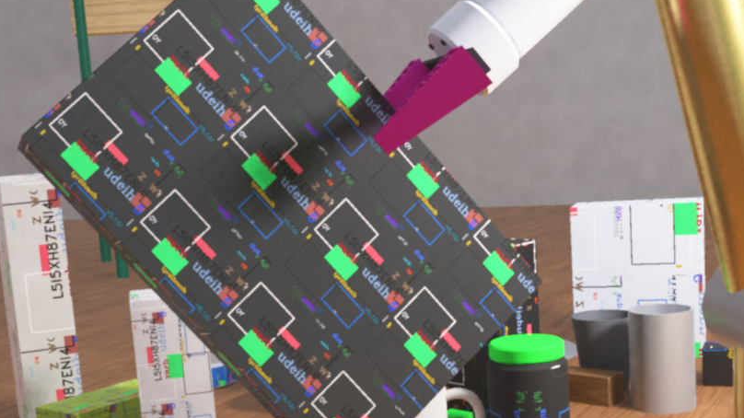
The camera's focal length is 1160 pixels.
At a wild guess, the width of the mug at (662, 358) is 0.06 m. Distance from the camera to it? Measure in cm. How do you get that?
True size ≈ 6.7 cm
Opposite edges: (630, 359), (694, 357)
Apparent size = √((694 - 630)² + (359 - 357)²) = 64 px
Depth = focal length × true size / apparent size = 1160 × 6.7 / 64 = 121.4 cm
